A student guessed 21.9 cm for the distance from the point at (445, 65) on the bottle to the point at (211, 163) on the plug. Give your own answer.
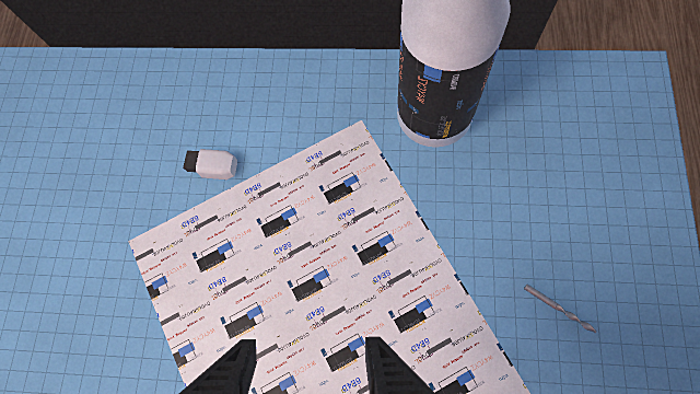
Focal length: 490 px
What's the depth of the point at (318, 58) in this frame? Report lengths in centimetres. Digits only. 43
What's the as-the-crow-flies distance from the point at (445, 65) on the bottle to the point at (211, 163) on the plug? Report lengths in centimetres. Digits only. 19.7
